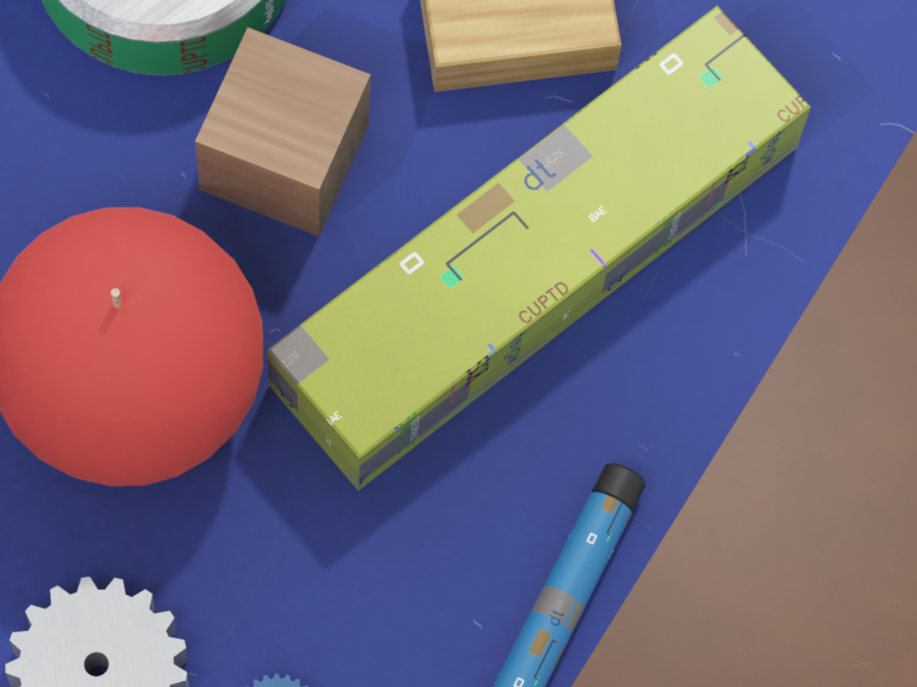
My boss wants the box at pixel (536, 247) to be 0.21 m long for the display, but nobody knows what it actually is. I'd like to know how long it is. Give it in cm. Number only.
18.3
